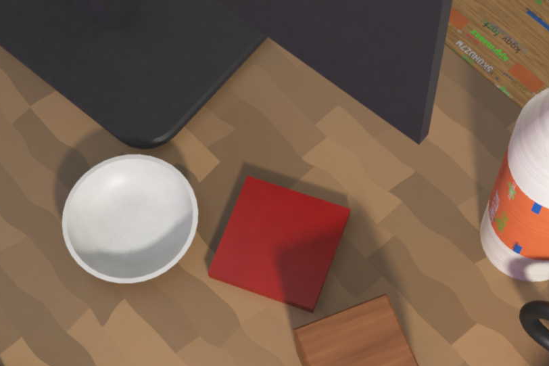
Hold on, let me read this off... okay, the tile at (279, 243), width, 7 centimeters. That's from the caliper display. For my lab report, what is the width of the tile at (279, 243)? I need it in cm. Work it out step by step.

Physical span ≈ 7.0 cm (given)
Answer: 7.0 cm
